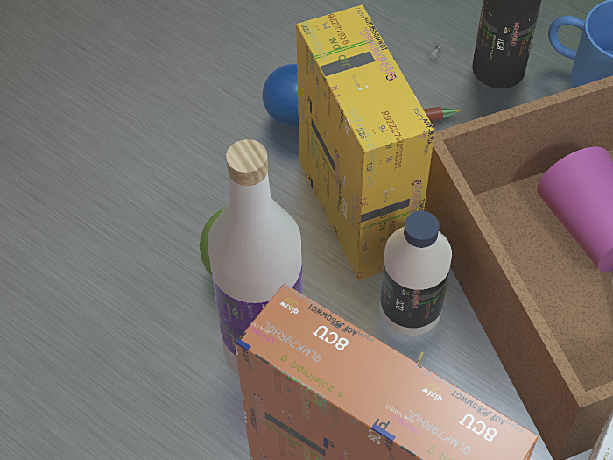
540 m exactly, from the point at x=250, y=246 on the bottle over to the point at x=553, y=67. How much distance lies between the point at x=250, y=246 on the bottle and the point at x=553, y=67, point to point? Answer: That 540 m doesn't fit this picture. I'd estimate 536 mm.
